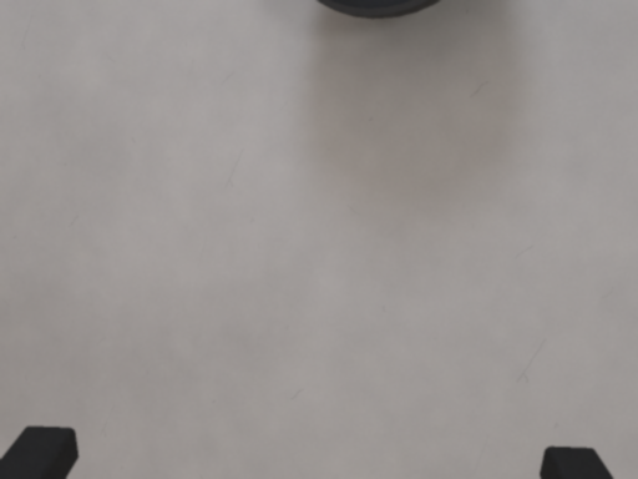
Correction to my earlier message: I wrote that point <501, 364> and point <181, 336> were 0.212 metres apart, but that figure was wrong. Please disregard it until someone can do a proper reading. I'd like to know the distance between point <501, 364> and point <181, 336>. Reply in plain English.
It comes to 0.193 metres.
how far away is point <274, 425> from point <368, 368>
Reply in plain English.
Approximately 0.07 metres.
